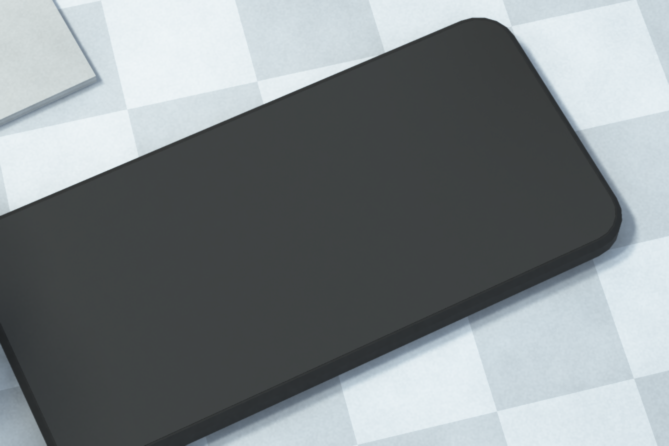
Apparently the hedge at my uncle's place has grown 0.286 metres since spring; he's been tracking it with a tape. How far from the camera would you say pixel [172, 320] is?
It's about 0.501 metres away.
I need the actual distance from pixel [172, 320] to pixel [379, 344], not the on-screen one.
My estimate is 0.052 metres.
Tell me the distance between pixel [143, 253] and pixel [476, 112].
Approximately 0.096 metres.
